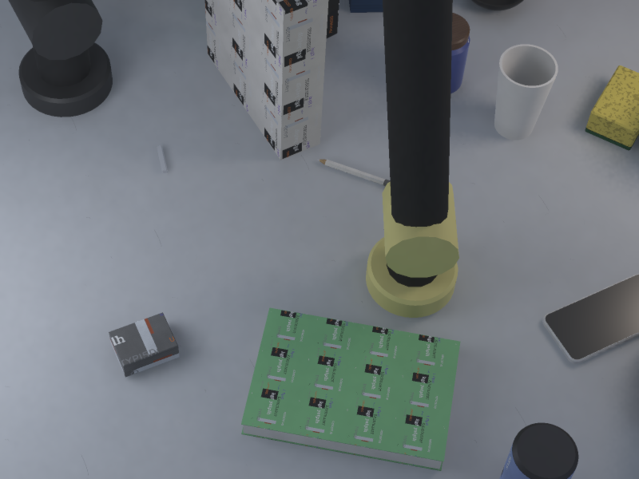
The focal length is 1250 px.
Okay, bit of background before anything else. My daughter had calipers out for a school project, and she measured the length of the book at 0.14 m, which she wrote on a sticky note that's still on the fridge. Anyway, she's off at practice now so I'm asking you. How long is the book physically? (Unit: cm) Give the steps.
Physical size: about 14.0 cm (given)
No estimate is needed, so the answer is 14.0 cm.
